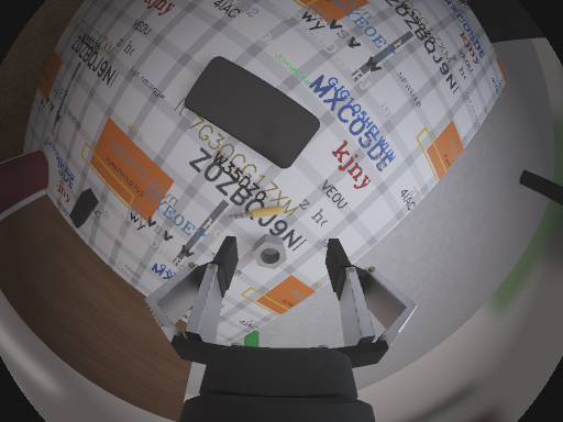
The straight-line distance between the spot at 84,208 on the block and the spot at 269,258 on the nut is 12.1 in.
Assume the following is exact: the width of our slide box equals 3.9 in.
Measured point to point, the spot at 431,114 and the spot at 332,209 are 8 in apart.
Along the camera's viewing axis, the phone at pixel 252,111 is 7.3 in out.
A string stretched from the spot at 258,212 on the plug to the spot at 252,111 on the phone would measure 4.5 in.
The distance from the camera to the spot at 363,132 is 8.2 in.
